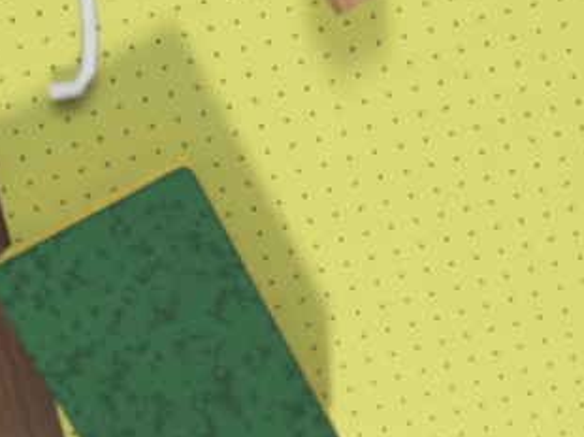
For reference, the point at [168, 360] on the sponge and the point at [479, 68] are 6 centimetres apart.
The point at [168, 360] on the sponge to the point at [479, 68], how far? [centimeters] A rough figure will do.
6
